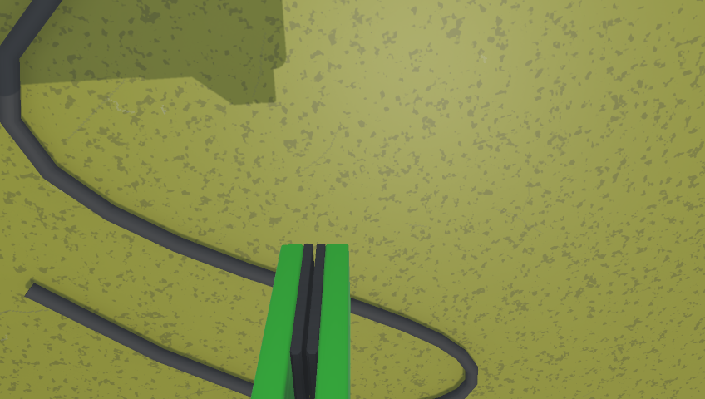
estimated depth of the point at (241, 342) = 0.264 m.
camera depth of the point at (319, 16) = 0.189 m.
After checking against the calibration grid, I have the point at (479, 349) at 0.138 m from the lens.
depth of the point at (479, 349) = 0.138 m.
